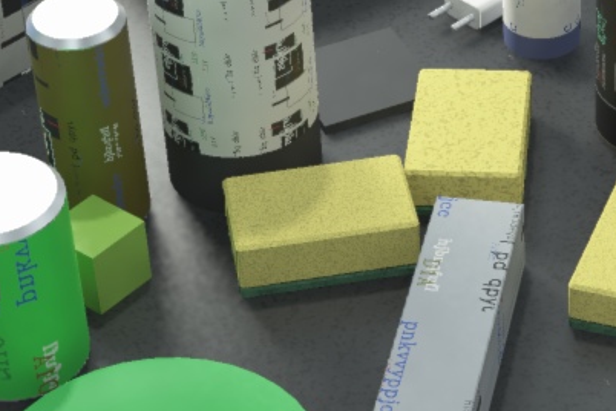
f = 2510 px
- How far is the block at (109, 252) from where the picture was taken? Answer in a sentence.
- The z-distance from the camera to the block at (109, 252) is 1.33 m.
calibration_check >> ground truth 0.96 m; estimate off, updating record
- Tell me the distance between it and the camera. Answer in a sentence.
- The z-distance from the camera to the block at (109, 252) is 0.96 m.
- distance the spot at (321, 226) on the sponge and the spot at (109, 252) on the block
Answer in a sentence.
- Going straight from the spot at (321, 226) on the sponge to the spot at (109, 252) on the block covers 0.08 m.
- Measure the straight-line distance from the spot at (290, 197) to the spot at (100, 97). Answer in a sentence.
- The segment joining the spot at (290, 197) and the spot at (100, 97) has a length of 0.08 m.
